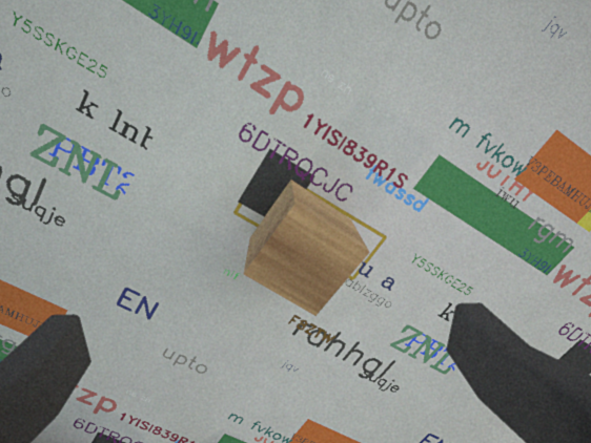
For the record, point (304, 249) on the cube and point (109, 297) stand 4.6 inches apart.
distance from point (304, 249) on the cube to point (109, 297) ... 4.6 inches
